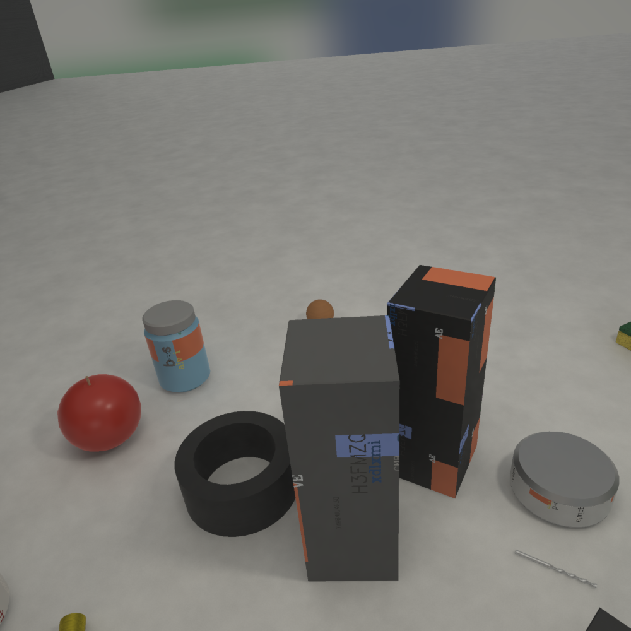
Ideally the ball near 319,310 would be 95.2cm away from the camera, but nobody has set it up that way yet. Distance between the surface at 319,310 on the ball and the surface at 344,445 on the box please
38.9cm or so.
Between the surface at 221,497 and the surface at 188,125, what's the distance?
200.6cm
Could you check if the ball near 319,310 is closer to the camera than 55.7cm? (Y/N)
N
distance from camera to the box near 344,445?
About 33.1cm from the camera.
